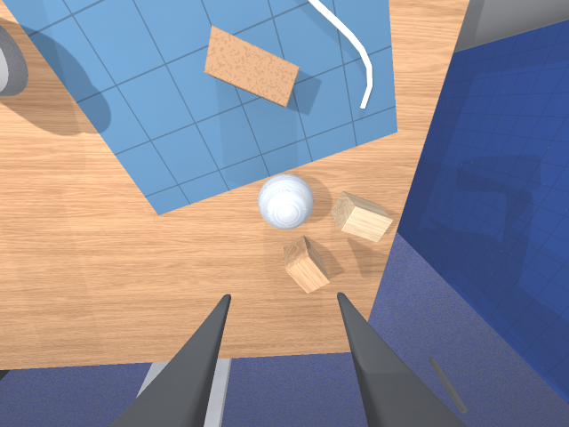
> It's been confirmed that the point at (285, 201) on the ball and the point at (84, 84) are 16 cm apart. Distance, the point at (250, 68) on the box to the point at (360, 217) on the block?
12.7 cm
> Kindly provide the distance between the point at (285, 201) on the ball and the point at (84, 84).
16 cm
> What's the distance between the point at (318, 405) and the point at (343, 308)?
225 cm
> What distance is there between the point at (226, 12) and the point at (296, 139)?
8.8 cm
